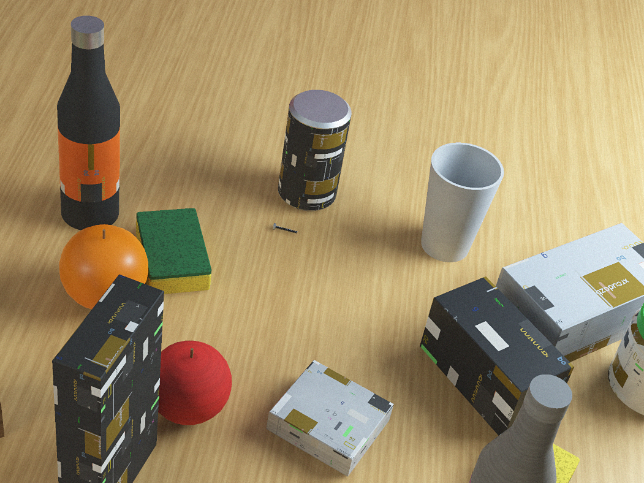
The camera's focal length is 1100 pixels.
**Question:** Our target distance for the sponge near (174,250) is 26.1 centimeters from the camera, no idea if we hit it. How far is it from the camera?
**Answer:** 110.1 centimeters

